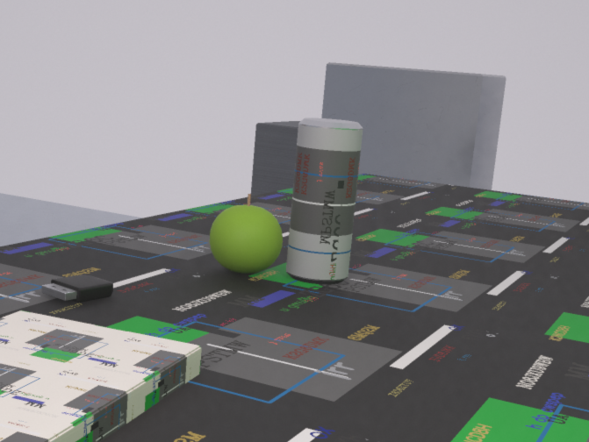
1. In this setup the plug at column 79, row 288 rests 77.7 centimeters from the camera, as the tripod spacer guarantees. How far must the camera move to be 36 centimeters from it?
41.7 centimeters
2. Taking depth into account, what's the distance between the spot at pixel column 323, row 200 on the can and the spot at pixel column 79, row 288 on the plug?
25.6 centimeters
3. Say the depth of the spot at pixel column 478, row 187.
231.9 centimeters
